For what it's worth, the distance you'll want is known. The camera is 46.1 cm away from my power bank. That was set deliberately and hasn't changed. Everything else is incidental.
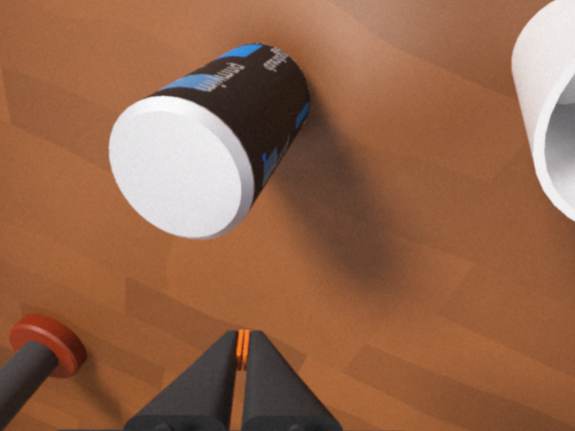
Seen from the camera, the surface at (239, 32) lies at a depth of 25.6 cm.
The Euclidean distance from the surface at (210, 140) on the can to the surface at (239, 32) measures 12.7 cm.
